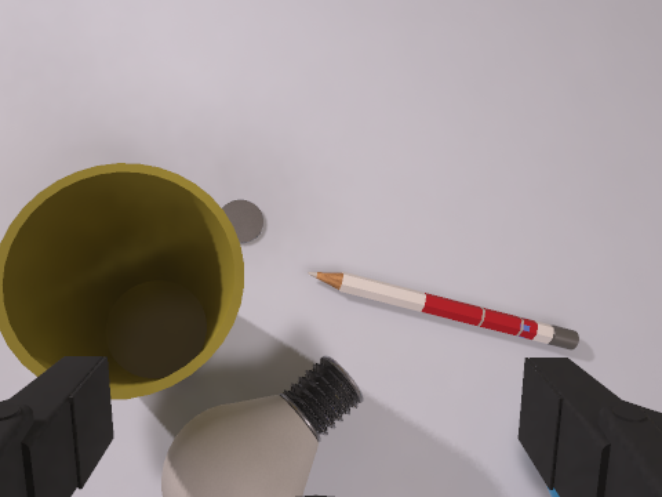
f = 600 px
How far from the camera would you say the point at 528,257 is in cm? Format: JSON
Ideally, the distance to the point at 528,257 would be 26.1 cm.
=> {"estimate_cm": 31.5}
